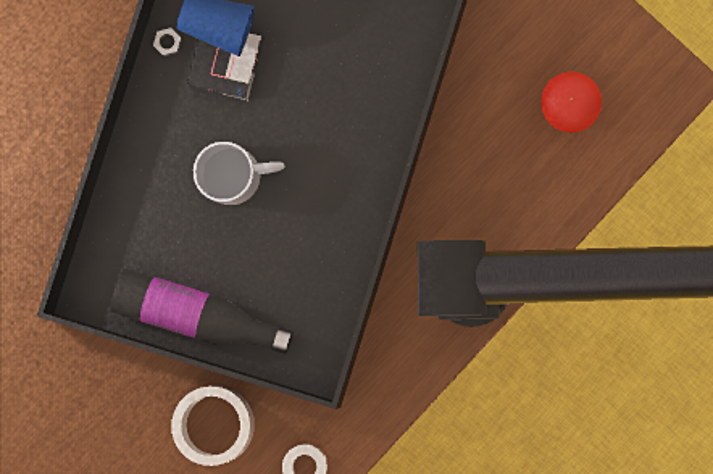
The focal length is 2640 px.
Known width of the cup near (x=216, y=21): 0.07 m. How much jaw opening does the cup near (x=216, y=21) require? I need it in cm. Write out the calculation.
Physical size ≈ 7.0 cm (your figure)
No estimate is needed, so the answer is 7.0 cm.
